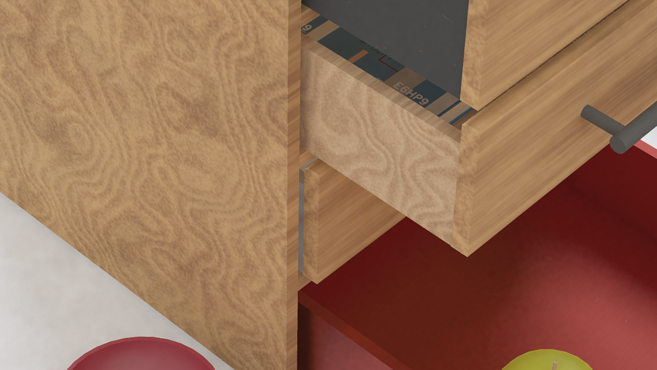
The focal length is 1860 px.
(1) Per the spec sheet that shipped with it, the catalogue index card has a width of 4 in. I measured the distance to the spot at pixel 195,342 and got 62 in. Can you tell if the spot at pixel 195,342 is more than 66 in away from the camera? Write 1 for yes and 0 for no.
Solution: 0
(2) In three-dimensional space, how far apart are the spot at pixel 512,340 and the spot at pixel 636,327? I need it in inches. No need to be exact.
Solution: 4 in
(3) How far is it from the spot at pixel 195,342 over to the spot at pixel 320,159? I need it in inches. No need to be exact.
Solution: 12 in
